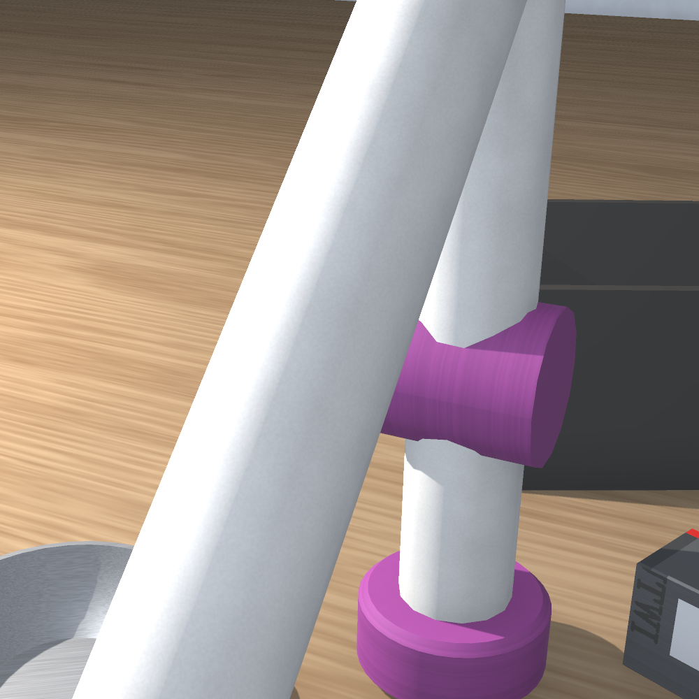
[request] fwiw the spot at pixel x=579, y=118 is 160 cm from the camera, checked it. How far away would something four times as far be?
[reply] 640 cm
